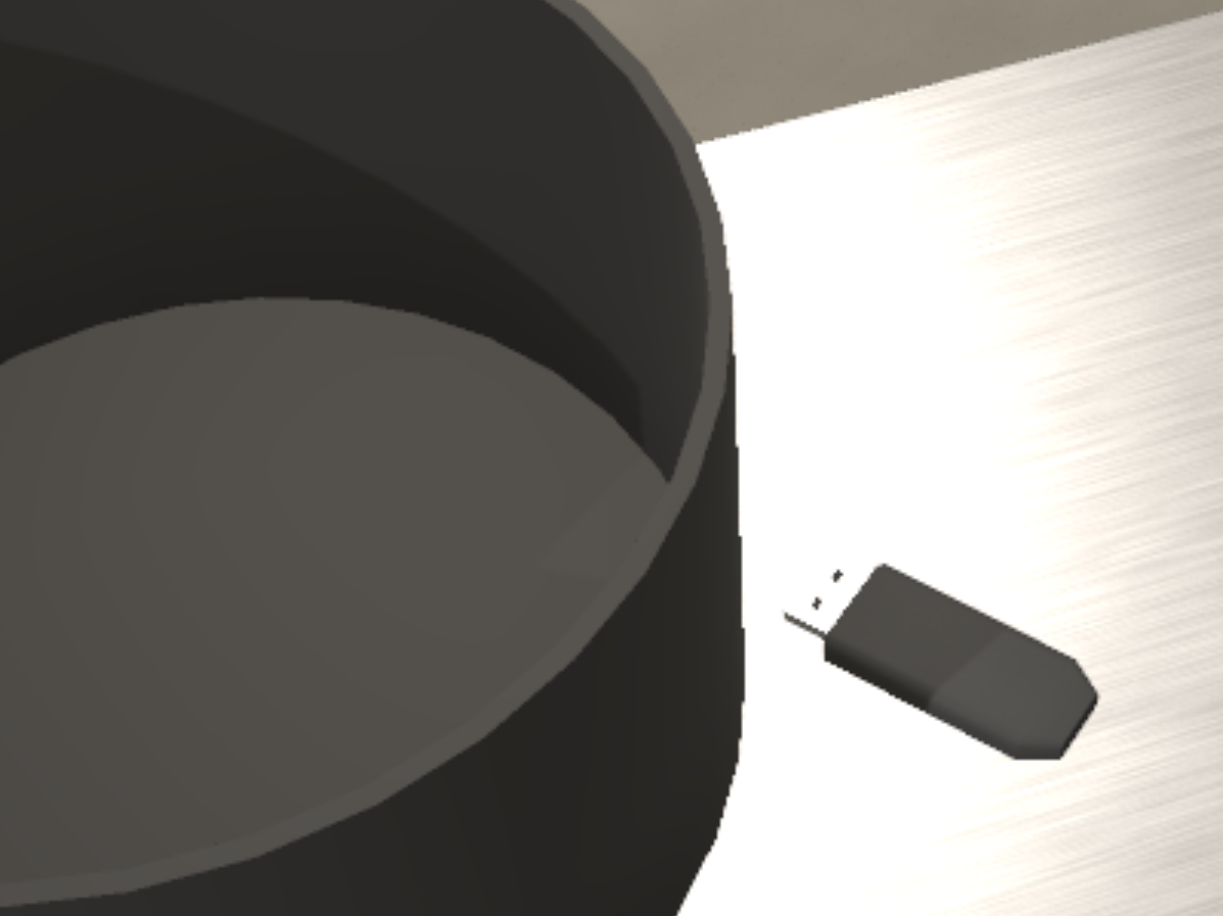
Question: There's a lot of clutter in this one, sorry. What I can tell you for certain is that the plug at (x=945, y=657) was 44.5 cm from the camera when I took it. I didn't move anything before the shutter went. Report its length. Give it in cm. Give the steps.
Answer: Distance ≈ 44.5 cm (your figure)
Edge pixels: (800, 586), (1080, 726)
Apparent size = √((1080 − 800)² + (726 − 586)²) = 313 px
Focal length ≈ 2820 px
Physical size = distance × apparent size / focal length = 44.5 × 313 / 2820 = 4.9 cm
